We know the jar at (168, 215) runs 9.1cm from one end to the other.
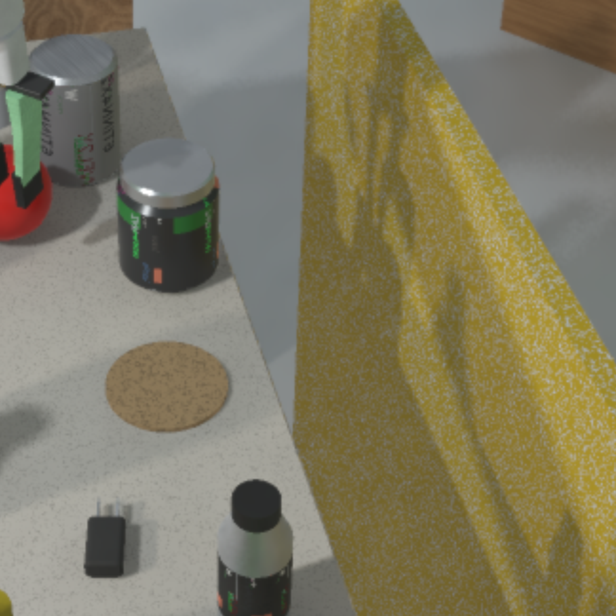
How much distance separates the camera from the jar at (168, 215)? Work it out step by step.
Actual span ~ 9.1 cm (from the question)
Edges: (167, 139), (167, 291)
Span in pixels = 291 - 139 = 152 px
Focal length ~ 1740 px
Depth = focal length * actual span / span in pixels = 1740 * 9.1 / 152 = 104.2 cm
